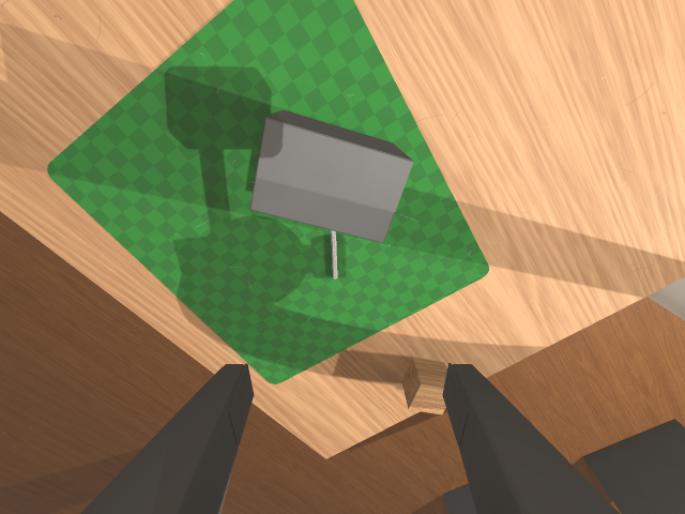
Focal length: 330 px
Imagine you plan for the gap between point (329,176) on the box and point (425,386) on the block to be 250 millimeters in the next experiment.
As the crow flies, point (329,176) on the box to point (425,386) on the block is 247 millimeters.
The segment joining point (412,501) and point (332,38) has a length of 2284 millimeters.
